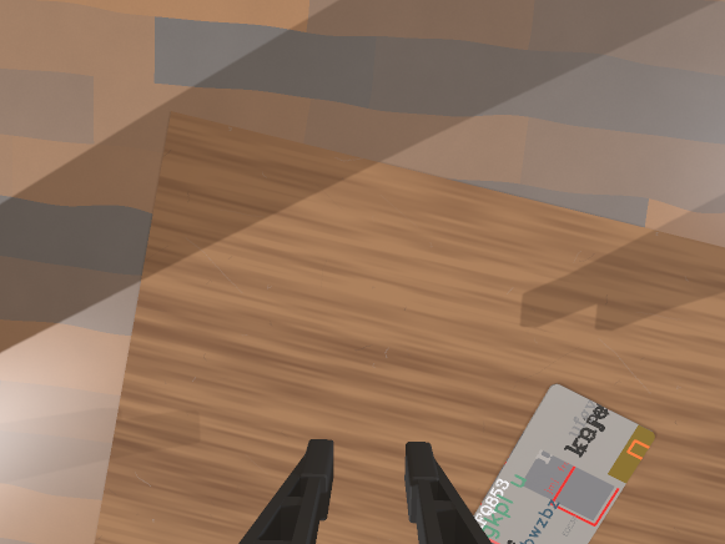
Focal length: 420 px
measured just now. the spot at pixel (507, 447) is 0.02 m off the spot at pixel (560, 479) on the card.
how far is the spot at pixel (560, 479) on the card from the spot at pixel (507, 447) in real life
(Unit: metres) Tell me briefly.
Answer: You said it's 0.02 m.
